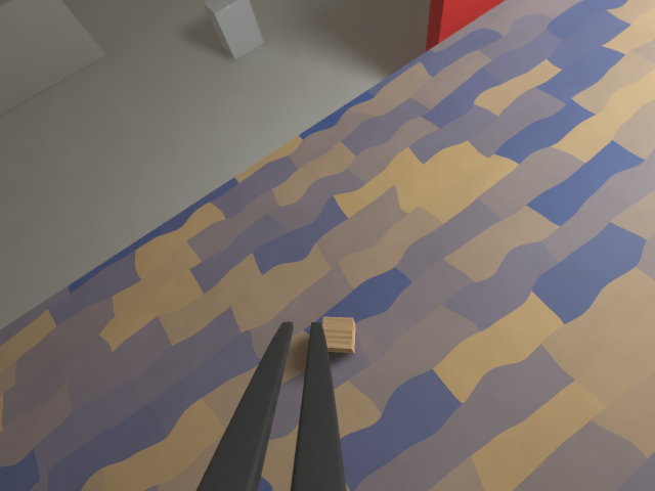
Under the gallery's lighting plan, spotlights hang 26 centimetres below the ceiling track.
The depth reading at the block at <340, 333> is 24 centimetres.
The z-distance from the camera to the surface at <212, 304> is 30 centimetres.
